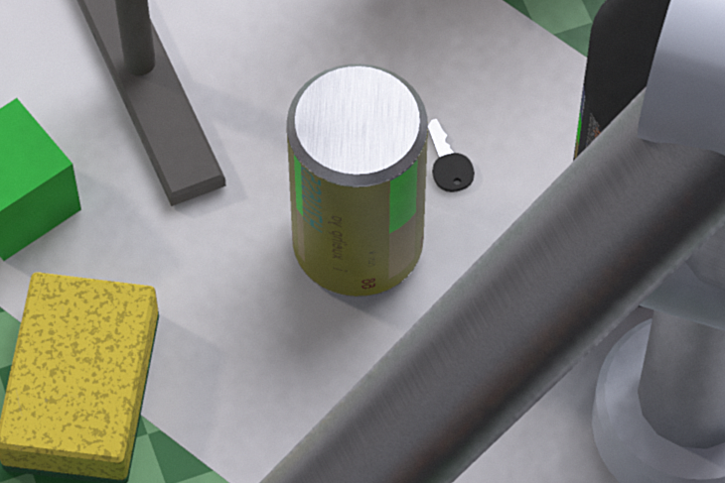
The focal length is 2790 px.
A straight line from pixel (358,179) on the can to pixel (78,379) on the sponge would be 17.2 centimetres long.
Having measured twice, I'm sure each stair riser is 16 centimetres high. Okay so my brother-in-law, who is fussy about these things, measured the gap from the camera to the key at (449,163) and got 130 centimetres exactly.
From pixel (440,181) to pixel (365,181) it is 12.6 centimetres.
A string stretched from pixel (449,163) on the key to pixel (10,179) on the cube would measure 20.4 centimetres.
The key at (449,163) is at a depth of 130 centimetres.
